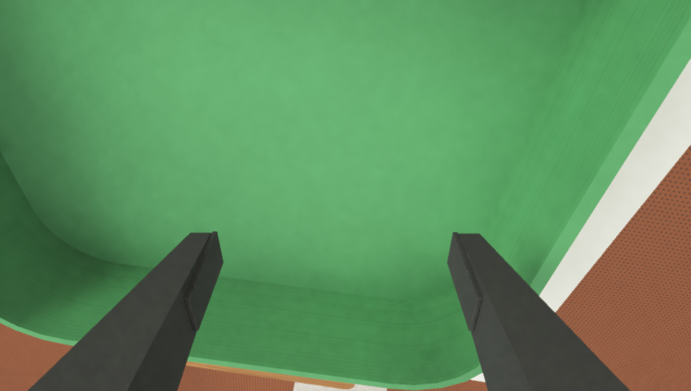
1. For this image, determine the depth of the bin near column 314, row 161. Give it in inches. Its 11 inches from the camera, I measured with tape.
11 inches.
